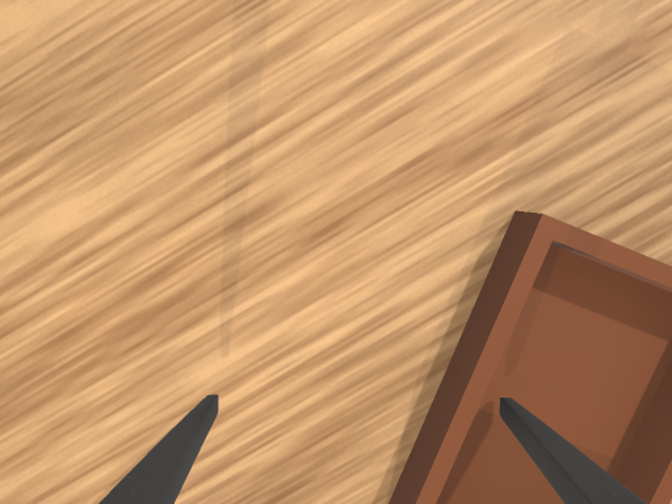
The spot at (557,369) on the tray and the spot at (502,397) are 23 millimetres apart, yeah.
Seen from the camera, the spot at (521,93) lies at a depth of 183 millimetres.
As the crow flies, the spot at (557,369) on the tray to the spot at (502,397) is 23 millimetres.
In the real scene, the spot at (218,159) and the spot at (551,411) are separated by 155 millimetres, point to point.
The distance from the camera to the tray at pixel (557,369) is 192 millimetres.
